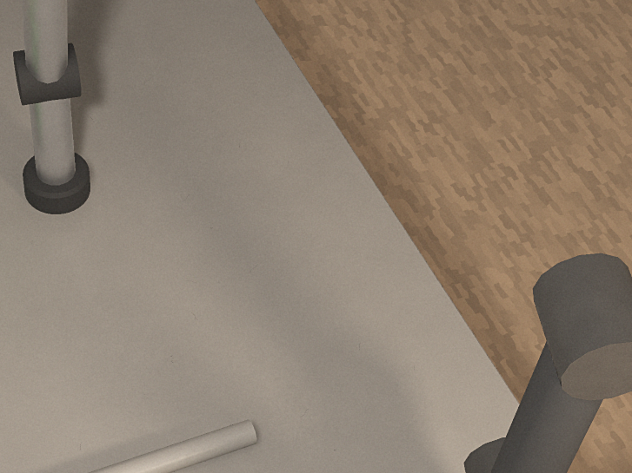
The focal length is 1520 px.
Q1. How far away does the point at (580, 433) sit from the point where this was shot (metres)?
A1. 1.19 m

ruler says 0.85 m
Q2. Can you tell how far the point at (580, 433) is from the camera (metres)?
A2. 0.85 m

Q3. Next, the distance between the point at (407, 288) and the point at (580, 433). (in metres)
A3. 0.33 m

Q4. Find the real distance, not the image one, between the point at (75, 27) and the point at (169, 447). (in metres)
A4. 0.44 m

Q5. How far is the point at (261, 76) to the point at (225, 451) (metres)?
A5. 0.38 m

